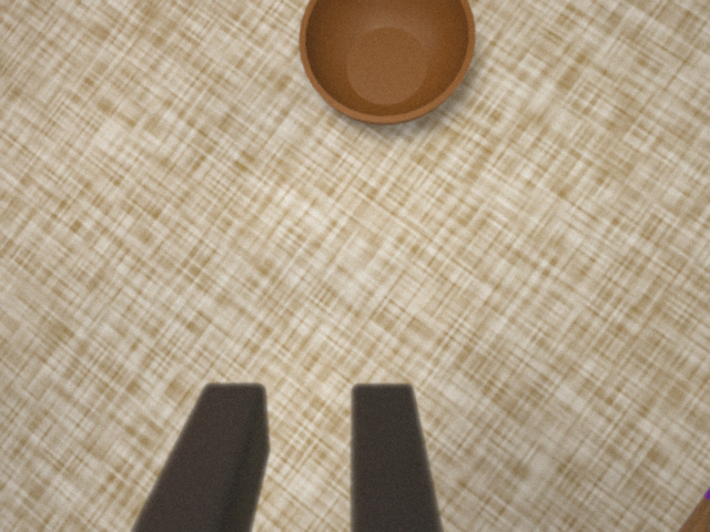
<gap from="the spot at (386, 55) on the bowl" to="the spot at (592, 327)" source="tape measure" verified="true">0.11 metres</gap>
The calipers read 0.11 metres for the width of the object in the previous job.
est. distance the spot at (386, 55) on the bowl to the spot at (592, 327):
0.11 metres
